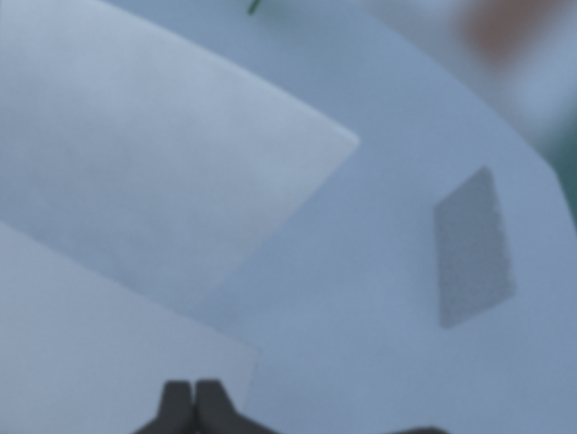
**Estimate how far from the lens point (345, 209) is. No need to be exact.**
roughly 209 cm

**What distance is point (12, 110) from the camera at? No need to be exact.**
roughly 60 cm

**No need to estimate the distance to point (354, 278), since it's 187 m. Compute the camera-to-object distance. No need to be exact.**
187 m can't be right. It looks like about 187 cm.

